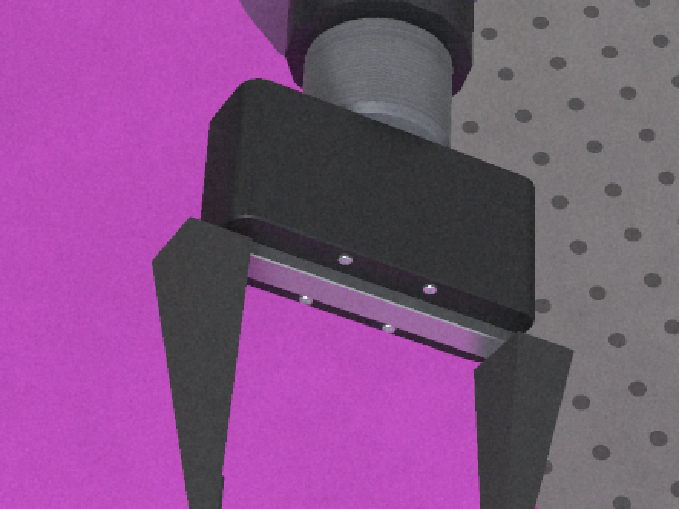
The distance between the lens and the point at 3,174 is 116.6 cm.
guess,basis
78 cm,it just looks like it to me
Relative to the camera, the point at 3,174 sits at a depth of 116.6 cm.
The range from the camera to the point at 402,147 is 88 cm.
